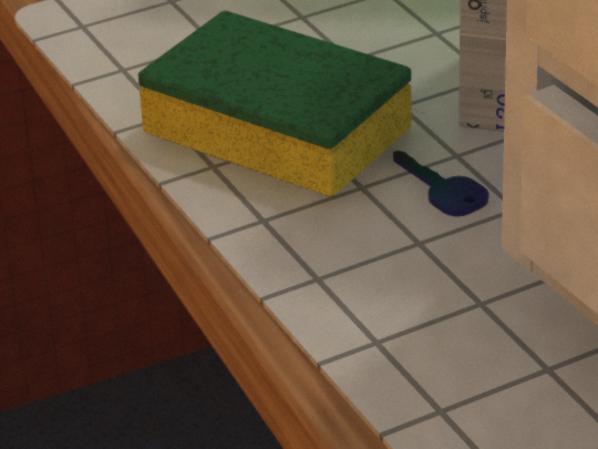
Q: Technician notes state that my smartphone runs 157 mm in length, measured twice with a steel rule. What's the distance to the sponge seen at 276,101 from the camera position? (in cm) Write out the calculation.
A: True span ≈ 9.6 cm
Edges: (150, 64), (396, 140)
Span in the image = √((396 − 150)² + (140 − 64)²) = 257 px
Focal length ≈ 2120 px
Depth = focal length × true span / span in the image = 2120 × 9.6 / 257 = 79.2 cm
